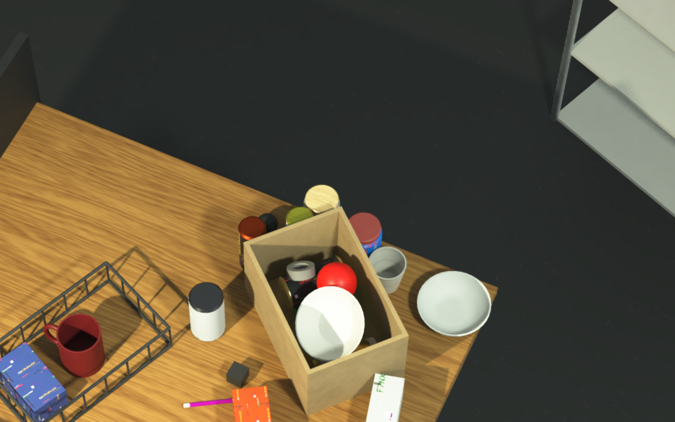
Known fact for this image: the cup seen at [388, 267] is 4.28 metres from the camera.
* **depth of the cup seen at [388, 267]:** 4.28 metres
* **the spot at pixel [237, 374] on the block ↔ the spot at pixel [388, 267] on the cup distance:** 0.41 metres
